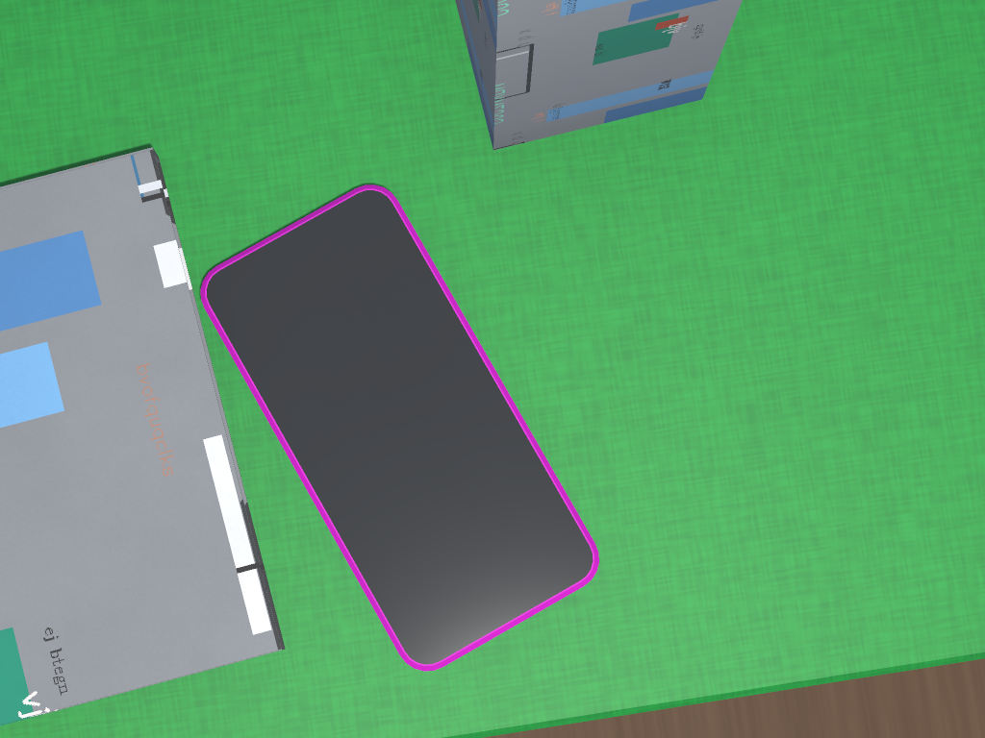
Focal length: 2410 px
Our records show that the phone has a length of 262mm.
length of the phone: 262mm.
